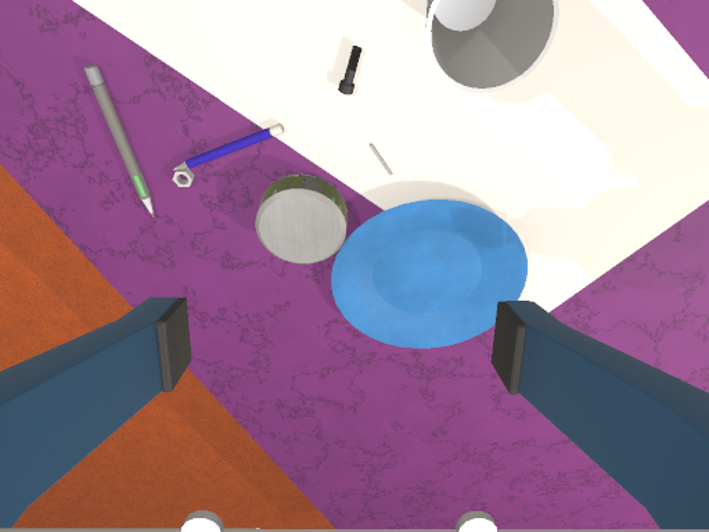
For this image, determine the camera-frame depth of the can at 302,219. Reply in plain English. Approximately 449 millimetres.
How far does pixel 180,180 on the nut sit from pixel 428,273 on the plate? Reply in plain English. Around 267 millimetres.
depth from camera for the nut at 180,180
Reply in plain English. The nut at 180,180 sits about 460 millimetres away.
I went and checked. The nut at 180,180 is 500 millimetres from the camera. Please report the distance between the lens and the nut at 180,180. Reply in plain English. 500 millimetres from the camera.
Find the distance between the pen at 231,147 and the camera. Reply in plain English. Depth: 471 millimetres.
